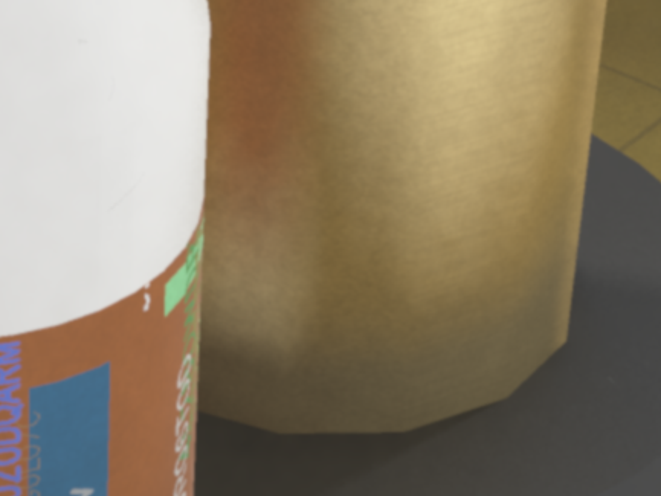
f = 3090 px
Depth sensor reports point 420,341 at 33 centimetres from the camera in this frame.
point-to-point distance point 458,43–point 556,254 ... 3.8 centimetres
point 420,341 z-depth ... 33 centimetres
